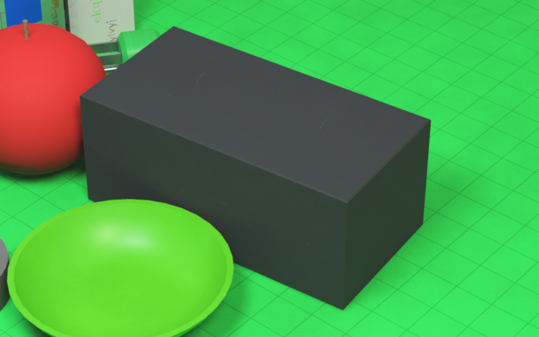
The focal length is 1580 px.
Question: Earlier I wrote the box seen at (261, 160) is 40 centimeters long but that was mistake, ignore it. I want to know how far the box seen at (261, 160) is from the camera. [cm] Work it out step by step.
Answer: Real size ≈ 17.8 cm
Edges: (80, 103), (420, 227)
Size in the image = √((420 − 80)² + (227 − 103)²) = 362 px
Distance = focal length × real size ÷ size in the image = 1580 × 17.8 ÷ 362 = 77.7 cm
